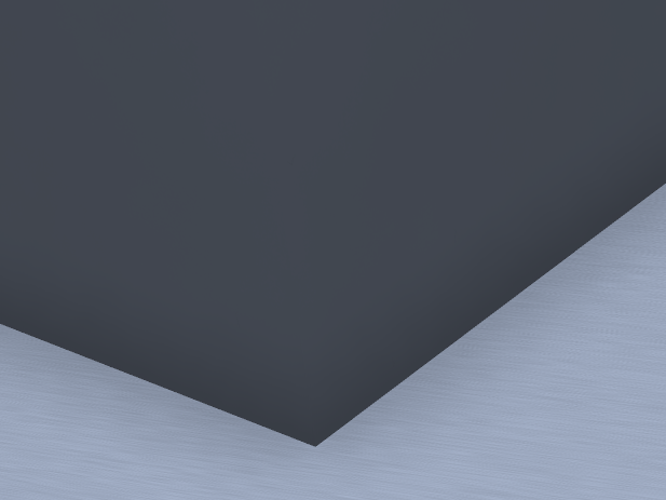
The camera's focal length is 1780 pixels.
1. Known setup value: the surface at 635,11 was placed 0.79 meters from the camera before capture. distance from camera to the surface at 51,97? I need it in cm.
69.8
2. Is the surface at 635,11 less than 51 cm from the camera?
no
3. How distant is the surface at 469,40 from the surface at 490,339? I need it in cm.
12.7
